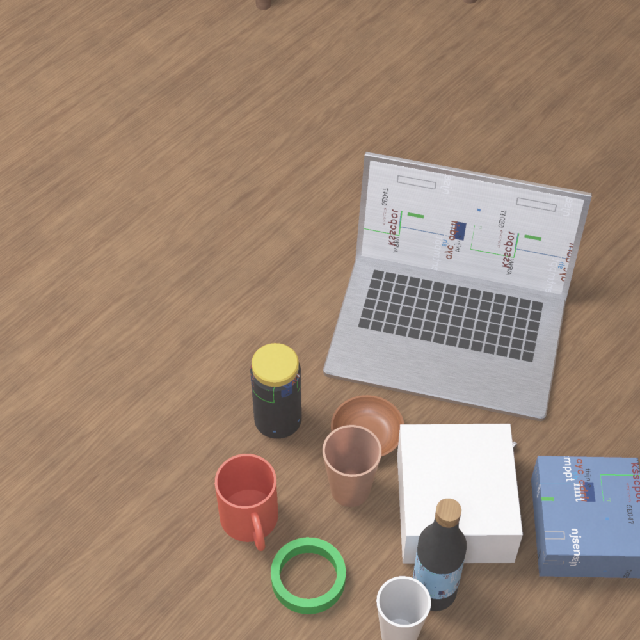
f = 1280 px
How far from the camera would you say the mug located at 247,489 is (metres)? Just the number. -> 1.76
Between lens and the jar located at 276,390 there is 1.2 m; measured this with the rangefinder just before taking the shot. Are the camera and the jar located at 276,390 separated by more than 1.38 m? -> no
